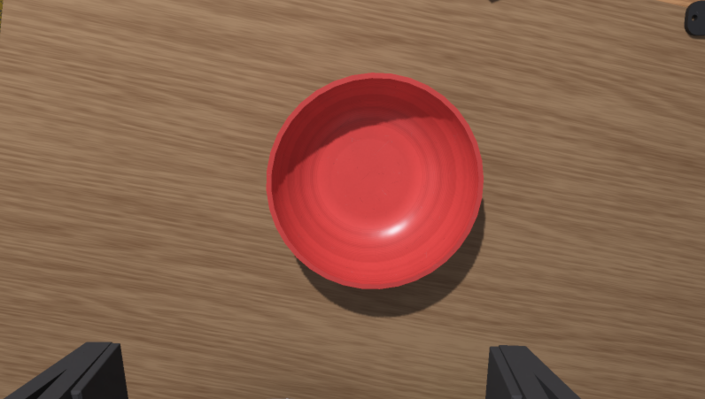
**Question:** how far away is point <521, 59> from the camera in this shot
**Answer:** approximately 34 cm

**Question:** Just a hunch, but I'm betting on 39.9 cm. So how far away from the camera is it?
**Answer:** approximately 34 cm

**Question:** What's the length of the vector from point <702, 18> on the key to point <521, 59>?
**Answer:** approximately 12 cm

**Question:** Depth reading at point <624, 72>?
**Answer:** approximately 34.5 cm

